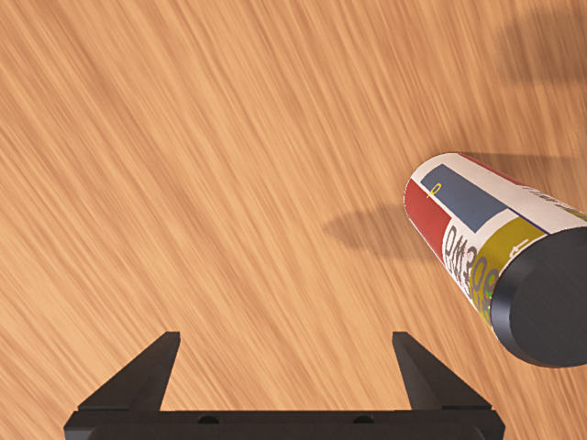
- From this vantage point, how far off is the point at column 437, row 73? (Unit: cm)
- 23.7 centimetres
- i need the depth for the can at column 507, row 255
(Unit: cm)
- 13.7 centimetres
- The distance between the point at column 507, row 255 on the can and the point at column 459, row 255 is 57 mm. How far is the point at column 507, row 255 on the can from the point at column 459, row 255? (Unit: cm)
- 5.7 centimetres
